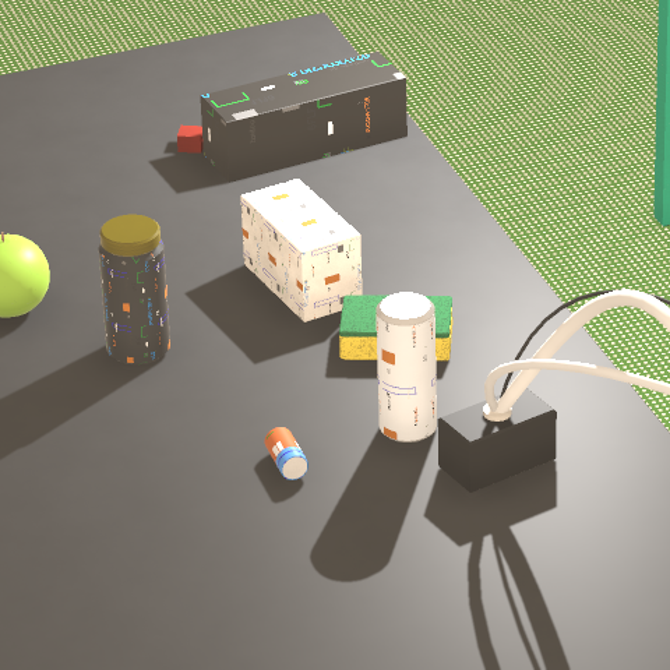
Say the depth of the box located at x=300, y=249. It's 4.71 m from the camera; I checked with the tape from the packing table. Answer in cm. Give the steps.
Distance ≈ 471.0 cm, as given
So the depth is 471.0 cm.
